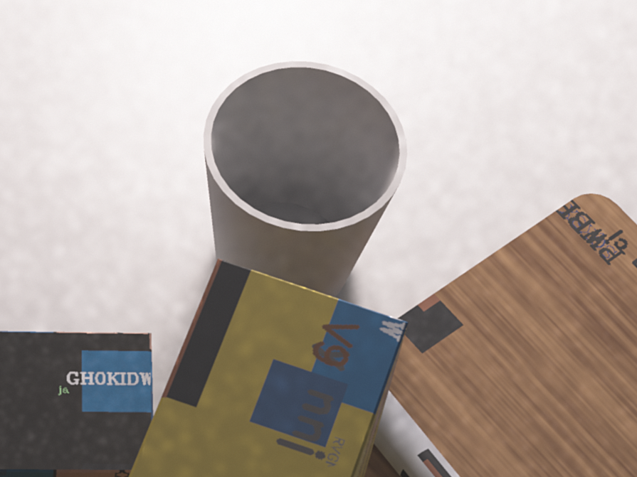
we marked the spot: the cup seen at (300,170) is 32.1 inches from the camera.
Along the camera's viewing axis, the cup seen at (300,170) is 32.1 inches out.
